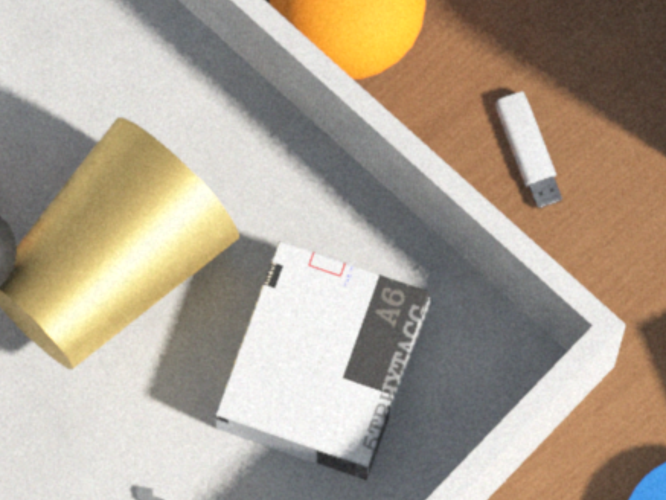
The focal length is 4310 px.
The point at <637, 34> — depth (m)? 1.99 metres.
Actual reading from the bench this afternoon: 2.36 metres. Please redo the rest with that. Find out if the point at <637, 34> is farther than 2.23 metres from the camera Yes.
